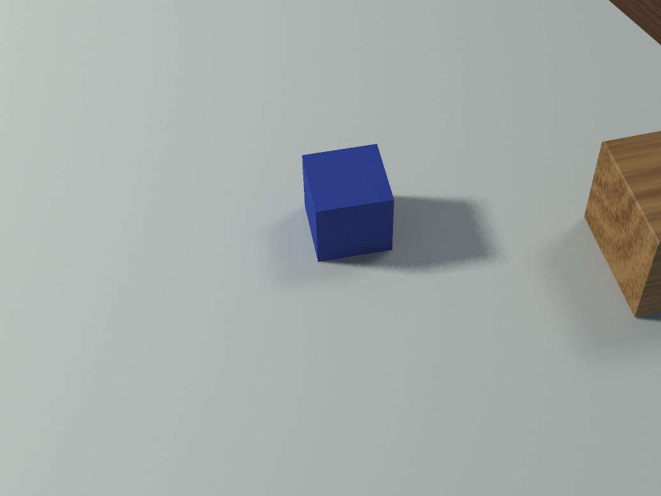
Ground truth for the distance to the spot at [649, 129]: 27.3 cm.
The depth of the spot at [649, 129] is 27.3 cm.
